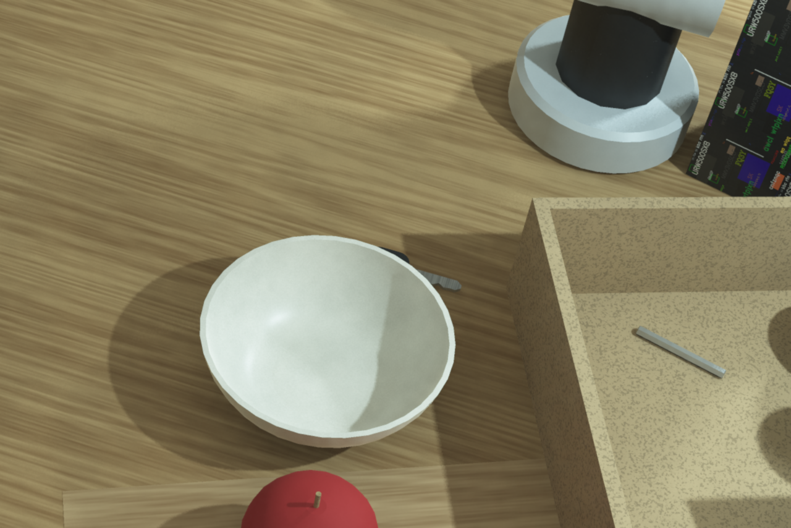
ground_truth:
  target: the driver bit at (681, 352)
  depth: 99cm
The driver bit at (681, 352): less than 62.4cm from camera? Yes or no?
no
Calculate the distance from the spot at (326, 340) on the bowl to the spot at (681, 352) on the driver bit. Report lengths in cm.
21.6cm
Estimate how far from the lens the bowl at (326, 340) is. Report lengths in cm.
96.3cm
